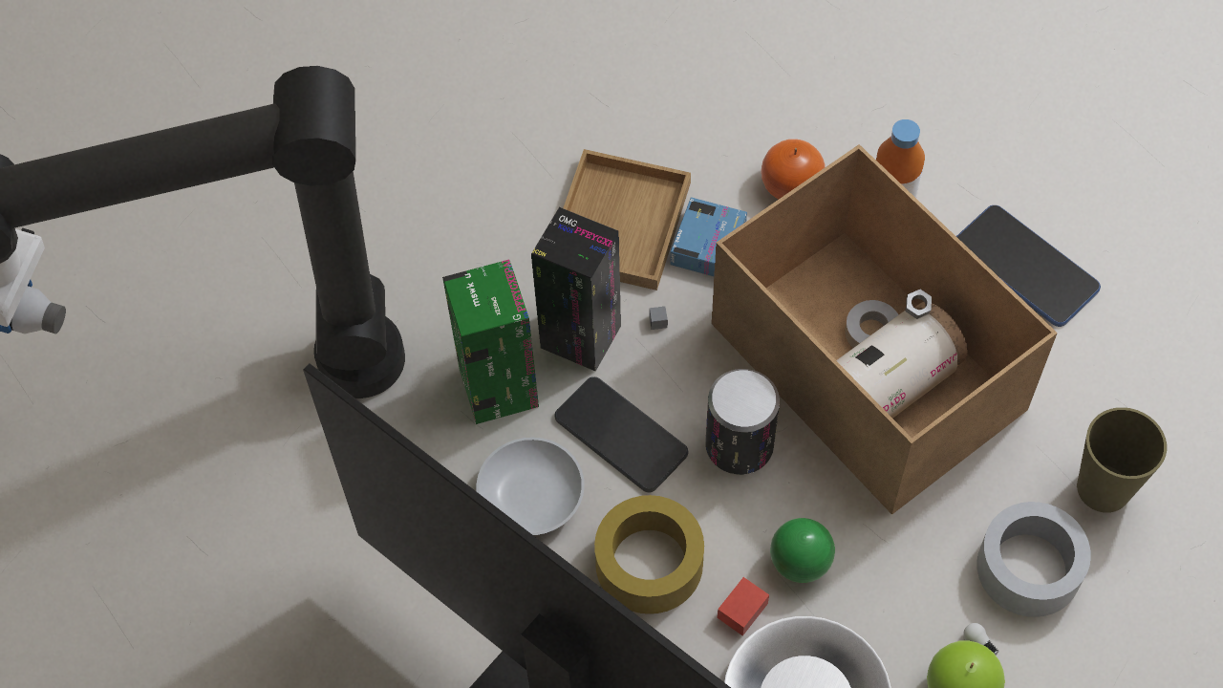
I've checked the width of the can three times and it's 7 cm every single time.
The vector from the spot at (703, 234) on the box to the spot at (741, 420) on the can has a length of 29 cm.
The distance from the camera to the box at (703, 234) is 212 cm.
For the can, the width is 7 cm.
